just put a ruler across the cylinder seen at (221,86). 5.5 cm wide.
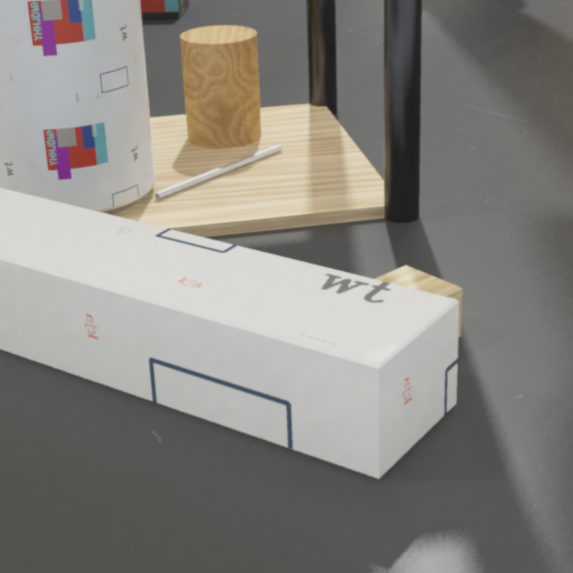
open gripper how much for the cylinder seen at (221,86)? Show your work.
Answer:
Physical size = 5.5 cm (given)
So the width is 5.5 cm.
